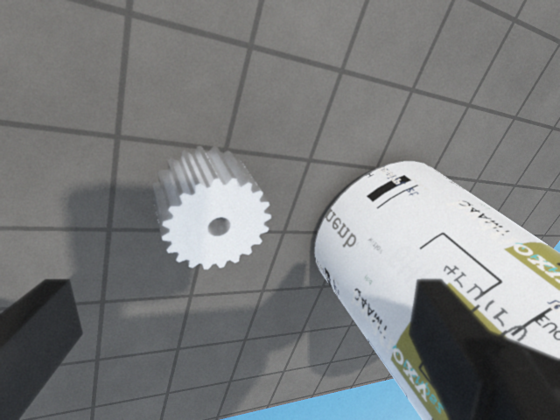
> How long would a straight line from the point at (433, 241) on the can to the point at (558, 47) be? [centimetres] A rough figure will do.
12 centimeters
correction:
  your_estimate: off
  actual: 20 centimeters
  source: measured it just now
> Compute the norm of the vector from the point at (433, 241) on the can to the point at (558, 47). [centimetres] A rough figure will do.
20 centimeters
